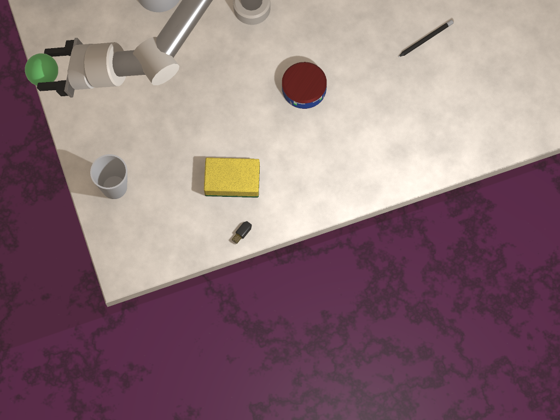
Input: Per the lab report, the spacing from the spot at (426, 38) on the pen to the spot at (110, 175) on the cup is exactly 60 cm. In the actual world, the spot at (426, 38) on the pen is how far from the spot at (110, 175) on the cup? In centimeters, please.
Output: 60 cm
